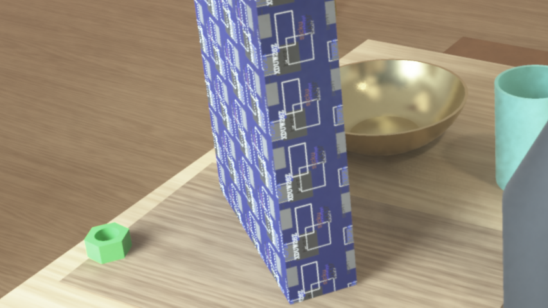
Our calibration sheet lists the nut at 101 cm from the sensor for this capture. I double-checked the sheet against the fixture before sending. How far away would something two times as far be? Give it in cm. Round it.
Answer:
Going by the figure you gave, it's 202 cm.
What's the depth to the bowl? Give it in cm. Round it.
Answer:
Depth: 125 cm.
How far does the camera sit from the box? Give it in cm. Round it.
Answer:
85 cm.
